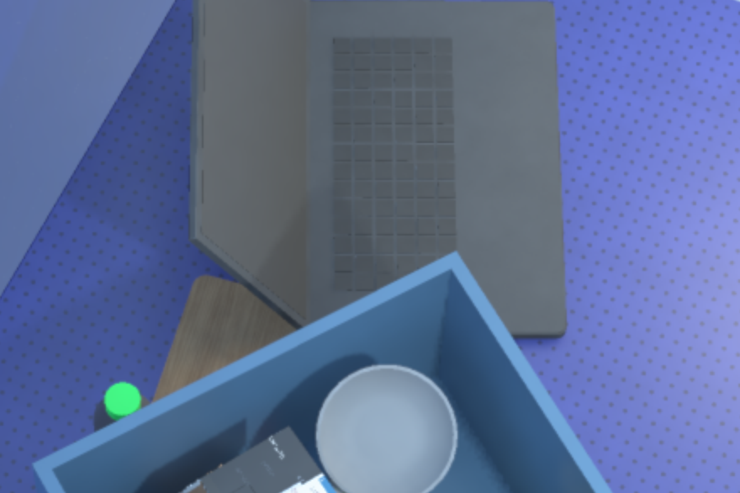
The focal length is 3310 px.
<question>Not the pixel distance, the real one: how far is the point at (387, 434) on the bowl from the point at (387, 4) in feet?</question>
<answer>1.7 ft</answer>
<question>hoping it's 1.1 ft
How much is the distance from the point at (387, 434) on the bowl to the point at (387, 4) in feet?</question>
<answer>1.7 ft</answer>
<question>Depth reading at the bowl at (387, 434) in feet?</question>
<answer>9.1 ft</answer>
